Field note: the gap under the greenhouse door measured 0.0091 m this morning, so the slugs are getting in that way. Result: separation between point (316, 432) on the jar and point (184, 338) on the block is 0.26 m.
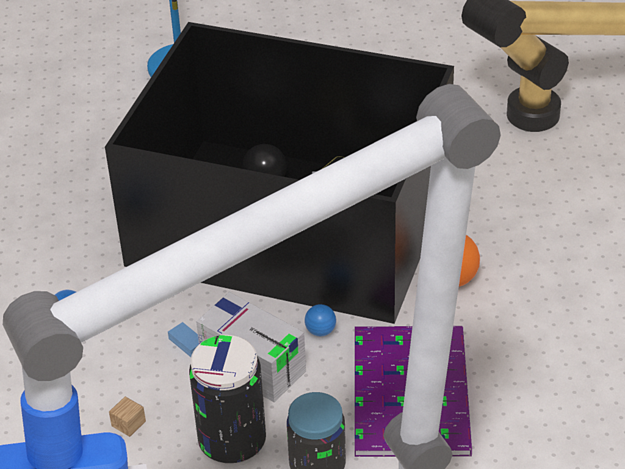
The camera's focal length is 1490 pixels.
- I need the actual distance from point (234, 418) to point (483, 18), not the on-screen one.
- 0.59 m
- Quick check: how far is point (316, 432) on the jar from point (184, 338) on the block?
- 0.26 m
